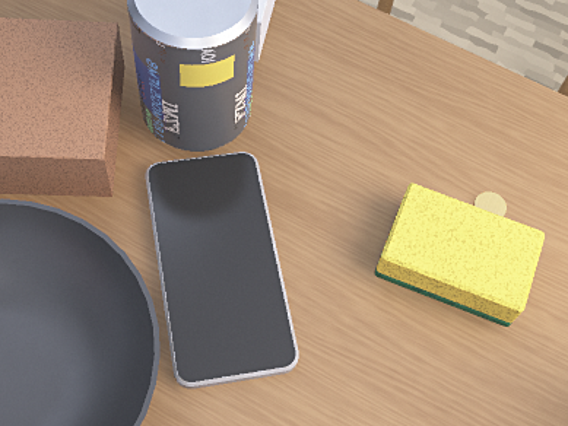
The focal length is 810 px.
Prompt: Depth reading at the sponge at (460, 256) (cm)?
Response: About 48.9 centimetres.

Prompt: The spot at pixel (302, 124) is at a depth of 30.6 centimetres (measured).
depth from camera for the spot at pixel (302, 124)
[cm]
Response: 30.6 centimetres.

